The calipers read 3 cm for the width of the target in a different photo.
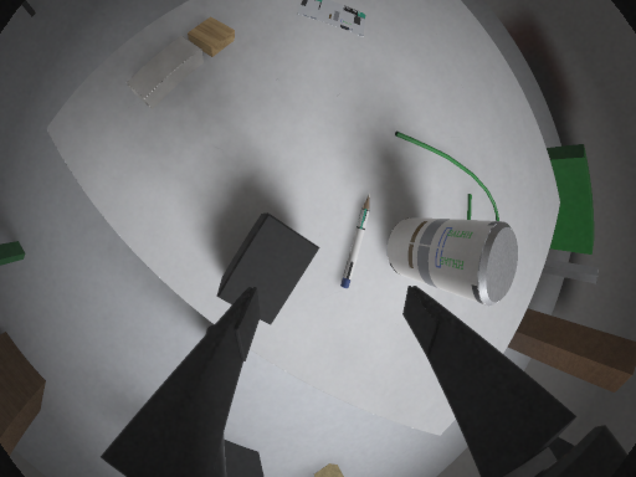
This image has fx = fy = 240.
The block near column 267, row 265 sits 15 cm from the camera.
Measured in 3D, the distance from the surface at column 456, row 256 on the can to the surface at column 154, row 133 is 27 cm.
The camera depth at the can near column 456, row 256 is 15 cm.
